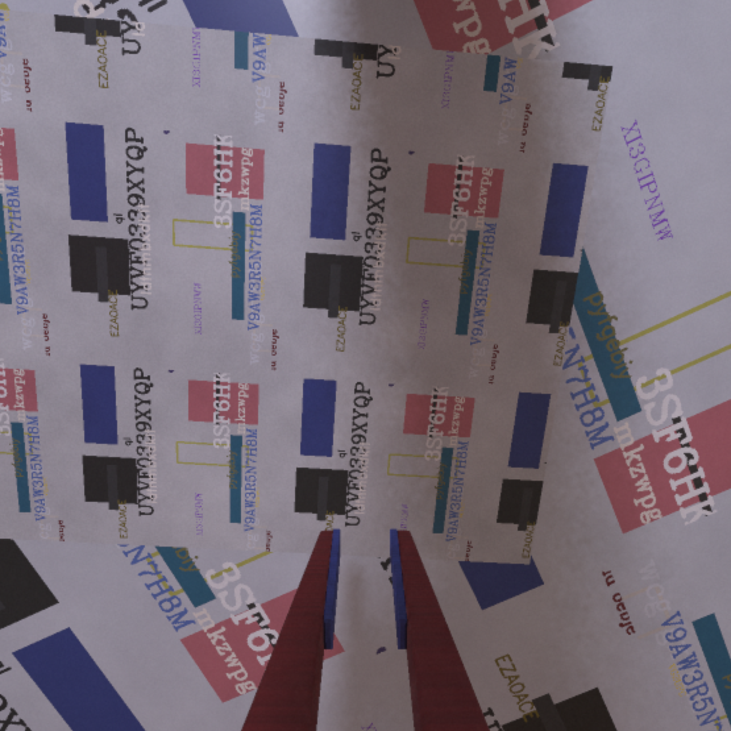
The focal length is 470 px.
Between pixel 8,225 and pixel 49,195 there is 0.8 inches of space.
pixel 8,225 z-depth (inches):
7.2
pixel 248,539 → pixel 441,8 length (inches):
8.9
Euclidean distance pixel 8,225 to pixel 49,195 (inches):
0.8
